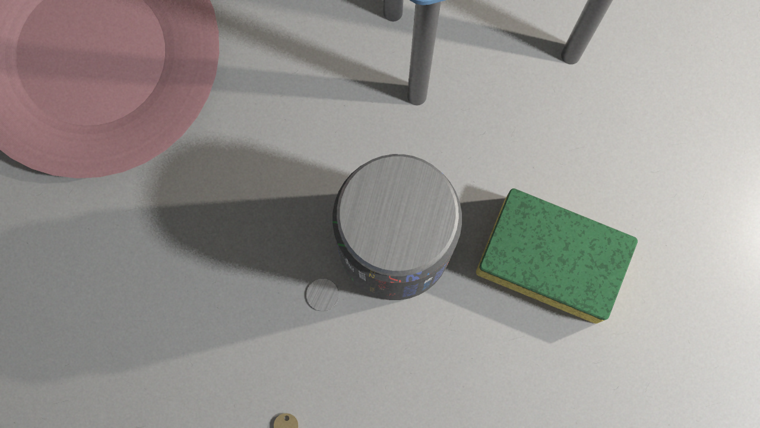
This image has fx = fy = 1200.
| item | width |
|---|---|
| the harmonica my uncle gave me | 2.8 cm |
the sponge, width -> Roughly 7 cm
